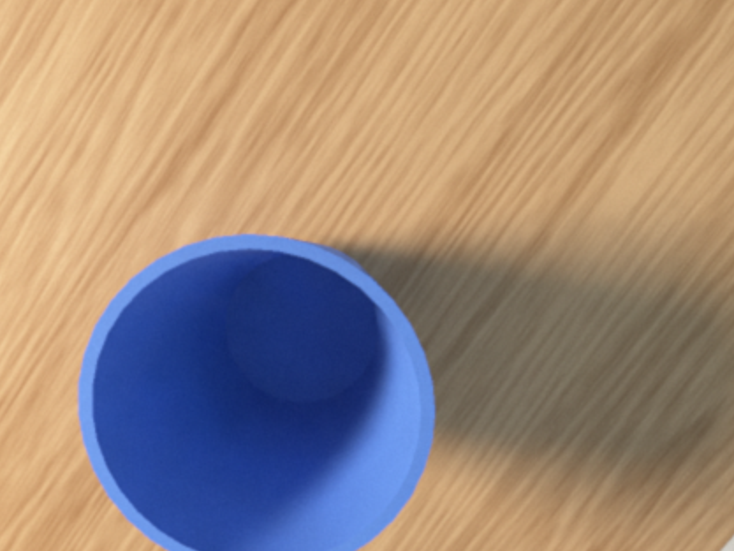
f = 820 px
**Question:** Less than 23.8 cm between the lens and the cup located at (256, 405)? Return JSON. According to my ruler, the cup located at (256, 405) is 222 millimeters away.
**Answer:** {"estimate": true}

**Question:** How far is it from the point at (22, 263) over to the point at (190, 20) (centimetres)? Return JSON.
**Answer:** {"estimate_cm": 8.2}

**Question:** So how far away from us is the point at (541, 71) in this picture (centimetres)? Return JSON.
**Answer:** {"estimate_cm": 21.8}

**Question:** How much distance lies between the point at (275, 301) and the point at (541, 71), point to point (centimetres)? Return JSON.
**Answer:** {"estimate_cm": 9.4}

